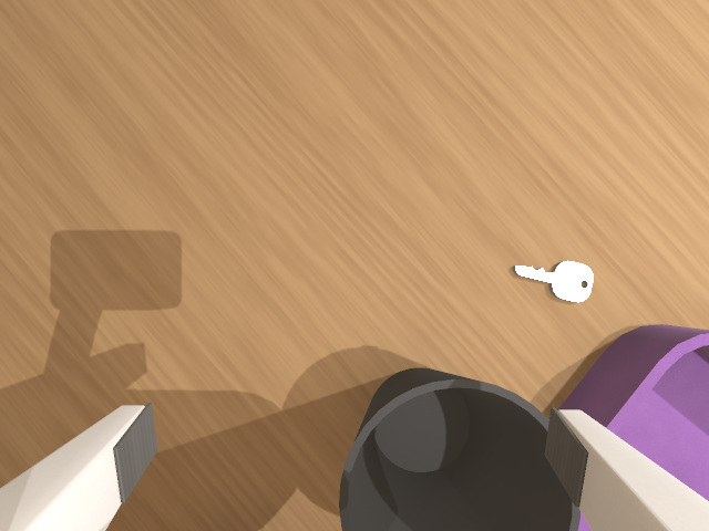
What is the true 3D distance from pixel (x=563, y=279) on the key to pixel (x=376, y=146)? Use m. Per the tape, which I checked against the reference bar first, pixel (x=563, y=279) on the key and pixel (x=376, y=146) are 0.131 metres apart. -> 0.131 metres
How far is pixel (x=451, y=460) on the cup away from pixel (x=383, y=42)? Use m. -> 0.243 metres
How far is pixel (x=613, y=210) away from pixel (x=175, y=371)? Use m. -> 0.267 metres
